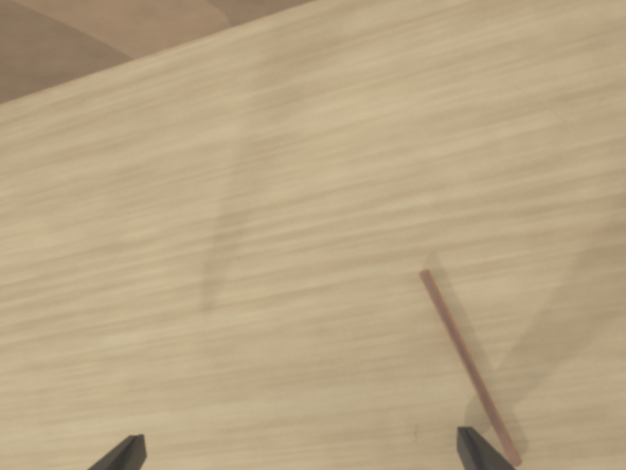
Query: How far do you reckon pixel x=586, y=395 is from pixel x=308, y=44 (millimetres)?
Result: 139 millimetres
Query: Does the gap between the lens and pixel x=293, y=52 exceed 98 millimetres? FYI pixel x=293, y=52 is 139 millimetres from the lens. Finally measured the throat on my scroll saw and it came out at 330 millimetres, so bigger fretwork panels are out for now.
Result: Yep
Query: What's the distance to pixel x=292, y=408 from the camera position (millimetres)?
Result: 149 millimetres
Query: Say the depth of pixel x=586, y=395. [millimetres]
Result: 129 millimetres
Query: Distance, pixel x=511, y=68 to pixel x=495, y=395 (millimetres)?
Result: 94 millimetres
